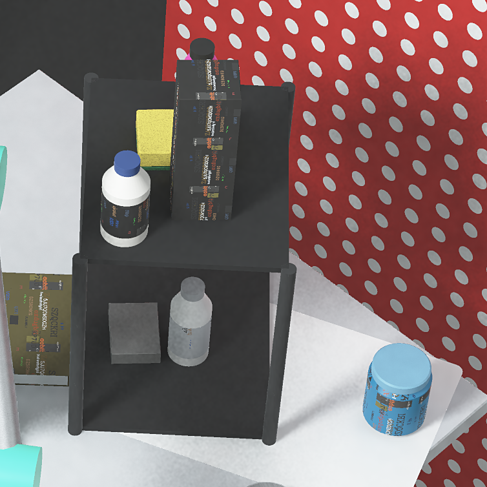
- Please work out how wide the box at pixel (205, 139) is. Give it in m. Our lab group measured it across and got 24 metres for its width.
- I think there's been a mix-up: it looks like 0.08 metres, not 24 metres.
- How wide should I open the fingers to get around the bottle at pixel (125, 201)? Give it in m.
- Approx. 0.05 metres.
